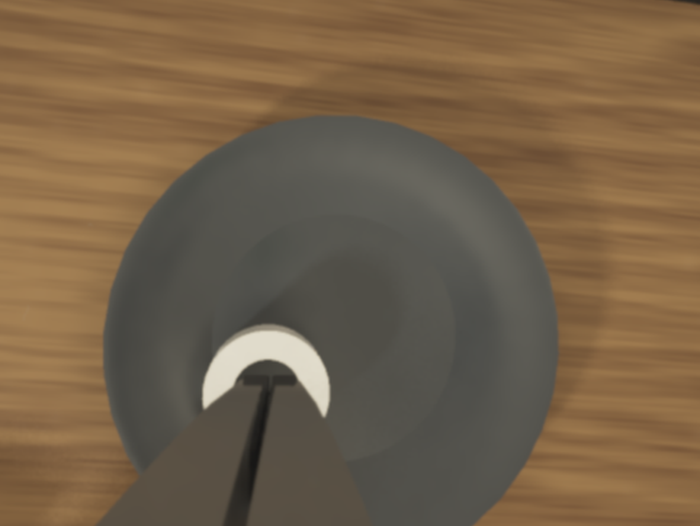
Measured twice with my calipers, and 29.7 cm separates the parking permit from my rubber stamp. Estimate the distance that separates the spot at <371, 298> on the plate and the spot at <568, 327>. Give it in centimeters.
11.2

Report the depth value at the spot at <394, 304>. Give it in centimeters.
26

